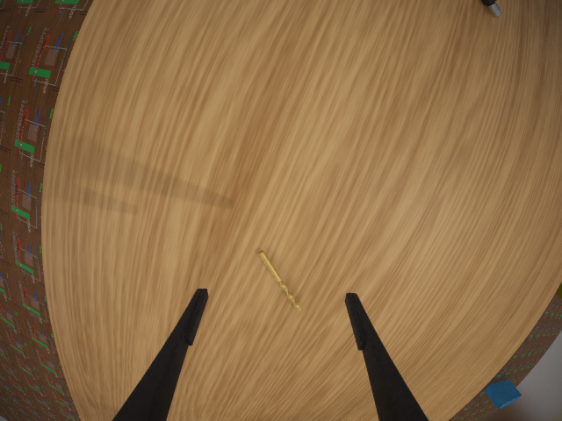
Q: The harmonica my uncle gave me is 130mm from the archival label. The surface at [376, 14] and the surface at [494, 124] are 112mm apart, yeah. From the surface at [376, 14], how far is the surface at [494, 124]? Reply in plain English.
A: I get 112mm.
